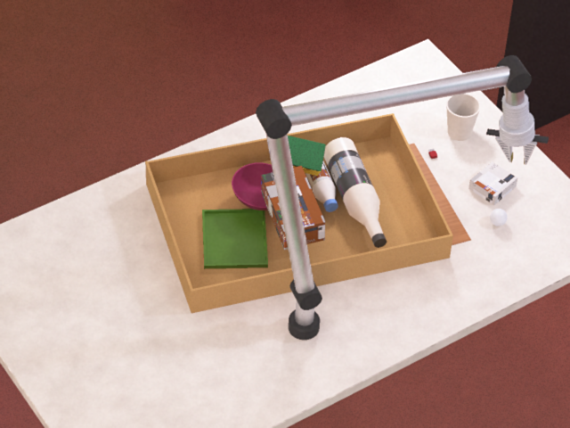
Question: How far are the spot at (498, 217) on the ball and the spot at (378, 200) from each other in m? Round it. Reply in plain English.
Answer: Straight-line distance, the spot at (498, 217) on the ball to the spot at (378, 200): 0.3 m.

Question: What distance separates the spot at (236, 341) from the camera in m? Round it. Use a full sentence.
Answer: In camera coordinates, the spot at (236, 341) has a depth of 4.1 m.

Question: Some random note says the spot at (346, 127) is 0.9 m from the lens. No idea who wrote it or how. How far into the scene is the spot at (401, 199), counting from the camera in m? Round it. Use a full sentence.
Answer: The depth of the spot at (401, 199) is 4.3 m.

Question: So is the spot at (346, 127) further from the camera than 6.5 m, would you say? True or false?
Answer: False

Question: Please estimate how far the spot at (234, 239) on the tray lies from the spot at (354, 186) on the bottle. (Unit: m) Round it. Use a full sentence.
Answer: A straight line from the spot at (234, 239) on the tray to the spot at (354, 186) on the bottle would be 0.3 m long.

